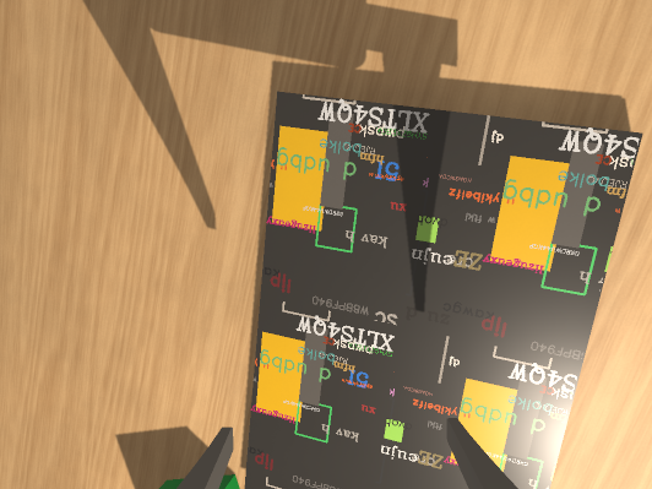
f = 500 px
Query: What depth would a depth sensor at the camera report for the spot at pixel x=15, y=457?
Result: Looks like 0.321 m.
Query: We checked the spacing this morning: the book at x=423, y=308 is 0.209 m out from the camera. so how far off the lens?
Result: 0.209 m, as you mentioned.
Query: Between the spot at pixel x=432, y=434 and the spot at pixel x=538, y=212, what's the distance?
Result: 0.106 m
